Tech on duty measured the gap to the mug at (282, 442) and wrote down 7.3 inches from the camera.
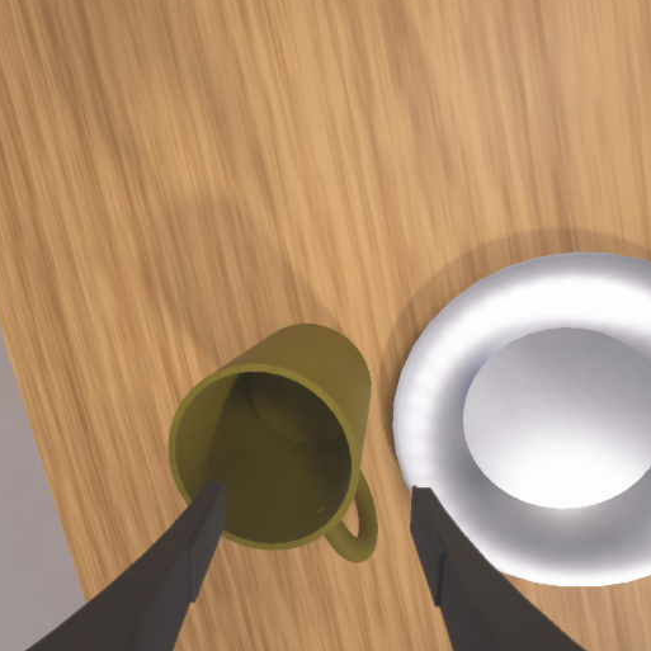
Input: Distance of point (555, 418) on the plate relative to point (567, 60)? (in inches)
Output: 5.4 inches
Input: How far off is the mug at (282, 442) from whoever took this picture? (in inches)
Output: 7.3 inches
